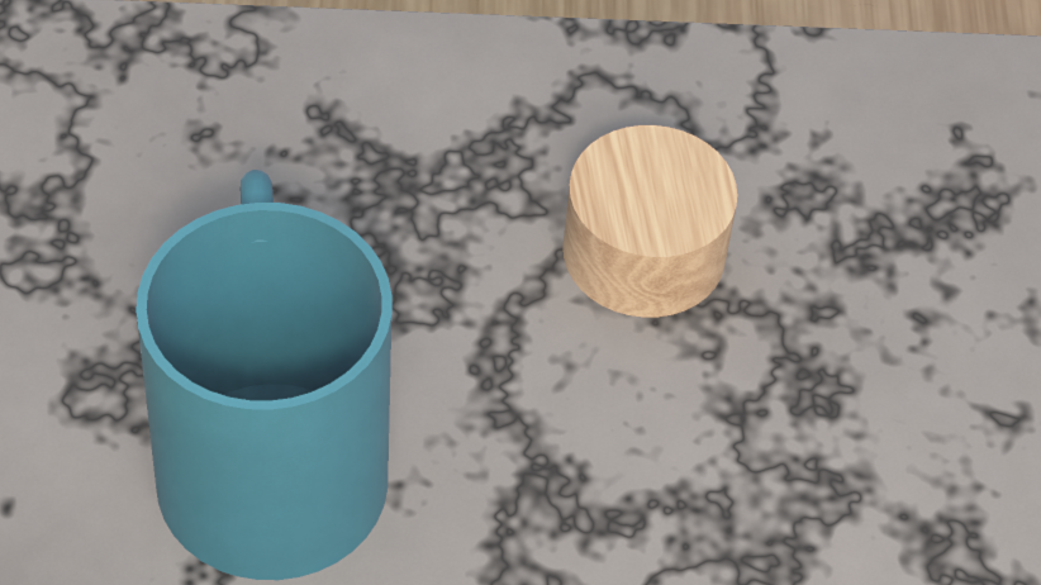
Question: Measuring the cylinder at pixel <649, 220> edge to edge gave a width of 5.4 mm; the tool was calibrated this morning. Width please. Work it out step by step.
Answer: 5.4 mm can't be right, so I'll go by the picture.
Depth: about 87.2 cm
Edge pixels: (567, 209), (730, 232)
Size in the image = sqrt((730 - 567)^2 + (232 - 209)^2) = 165 px
Focal length: about 2660 px
Physical size = depth * size in the image / focal length = 87.2 * 165 / 2660 = 5.4 cm
